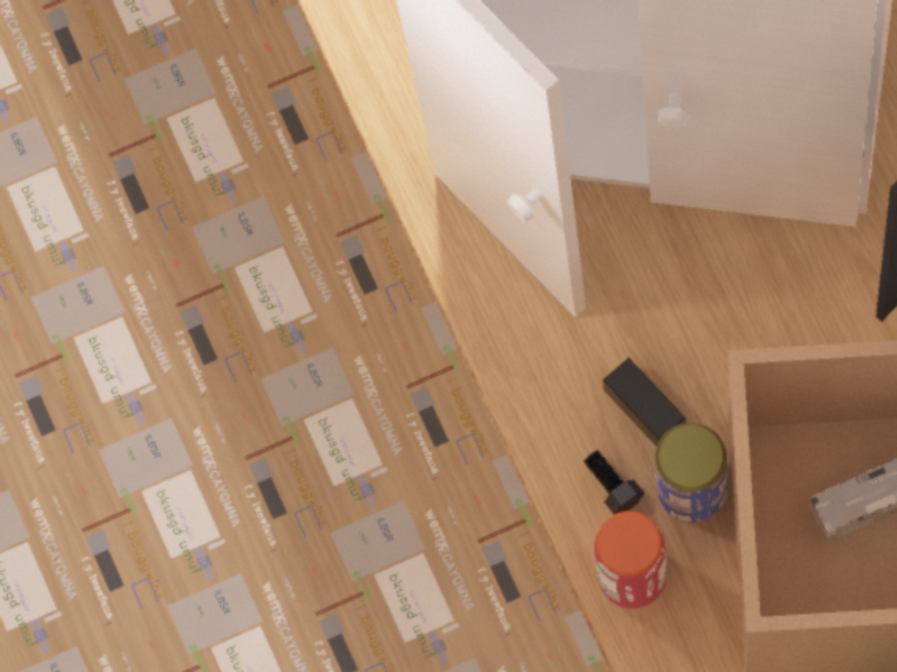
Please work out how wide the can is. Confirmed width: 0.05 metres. 0.05 metres
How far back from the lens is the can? roughly 2.94 metres
